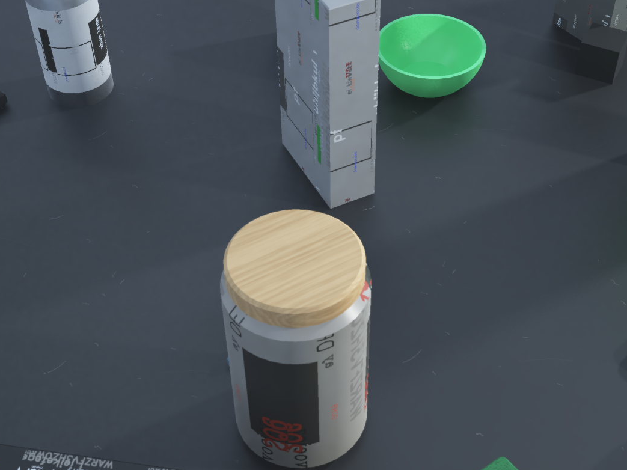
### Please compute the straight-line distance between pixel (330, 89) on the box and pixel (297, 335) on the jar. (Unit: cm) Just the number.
22.5

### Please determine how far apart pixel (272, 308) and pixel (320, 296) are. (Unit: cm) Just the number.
2.5

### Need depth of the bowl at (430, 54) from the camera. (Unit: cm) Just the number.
89.3

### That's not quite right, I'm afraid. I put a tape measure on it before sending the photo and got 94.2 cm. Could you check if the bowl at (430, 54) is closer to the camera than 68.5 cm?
no

